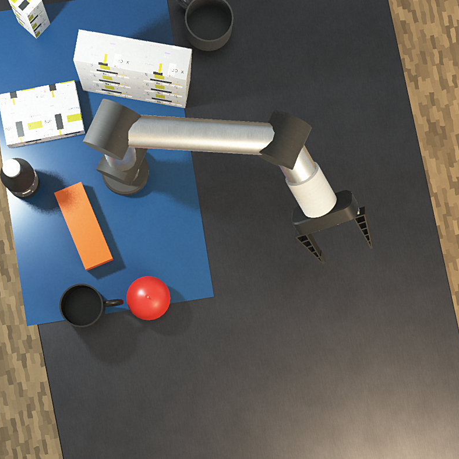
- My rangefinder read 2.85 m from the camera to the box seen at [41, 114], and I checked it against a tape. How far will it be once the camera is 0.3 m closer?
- 2.55 m
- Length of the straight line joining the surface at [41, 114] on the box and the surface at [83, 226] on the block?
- 0.22 m
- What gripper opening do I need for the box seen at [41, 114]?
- 0.1 m
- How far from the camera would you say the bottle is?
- 2.7 m
